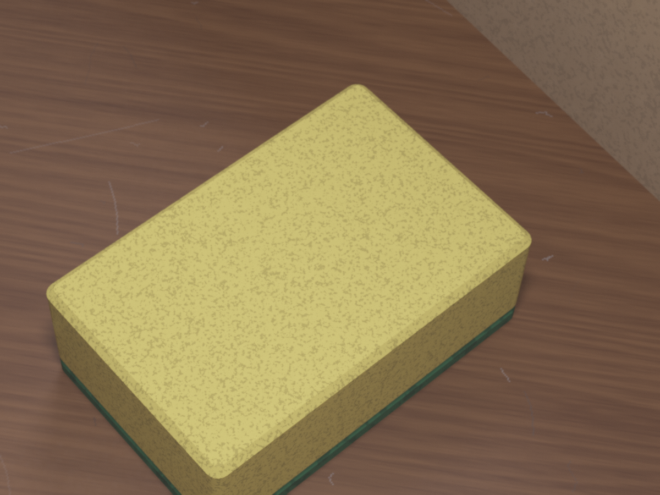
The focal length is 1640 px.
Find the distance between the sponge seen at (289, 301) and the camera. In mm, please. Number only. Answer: 417
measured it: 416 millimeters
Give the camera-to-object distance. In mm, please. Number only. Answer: 416
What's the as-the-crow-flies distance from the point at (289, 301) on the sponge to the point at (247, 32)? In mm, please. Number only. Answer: 132
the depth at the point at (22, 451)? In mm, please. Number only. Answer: 434
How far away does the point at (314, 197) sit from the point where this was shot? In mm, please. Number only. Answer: 434
